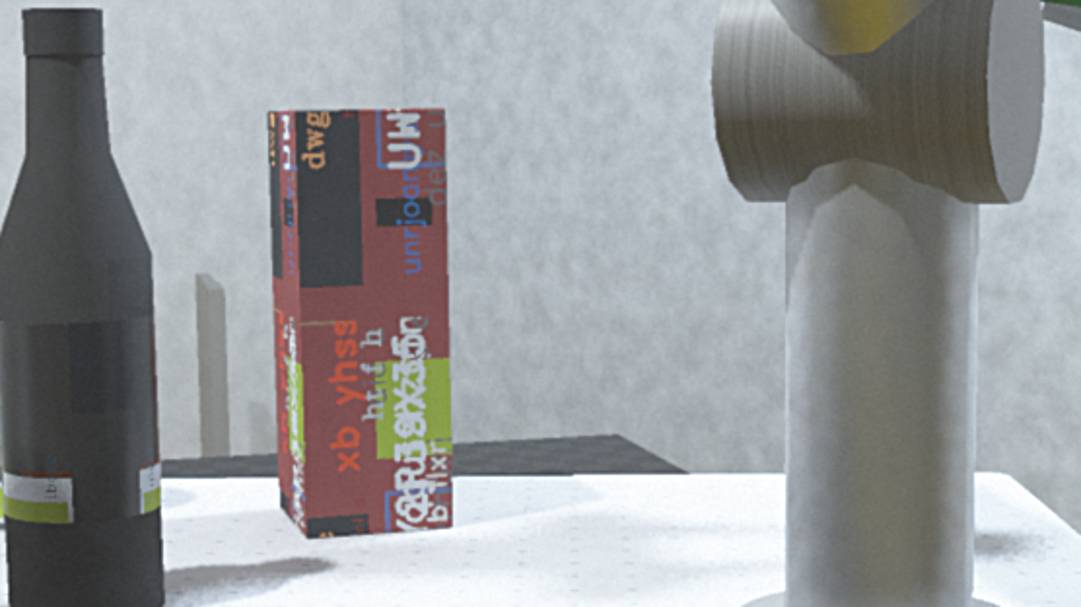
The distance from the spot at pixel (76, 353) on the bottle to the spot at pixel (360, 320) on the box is 0.18 m.
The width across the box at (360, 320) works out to 0.08 m.
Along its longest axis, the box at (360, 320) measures 0.19 m.
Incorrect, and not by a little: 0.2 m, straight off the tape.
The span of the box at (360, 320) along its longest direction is 0.2 m.
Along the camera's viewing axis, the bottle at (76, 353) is 0.73 m out.
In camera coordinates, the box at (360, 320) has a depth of 0.89 m.
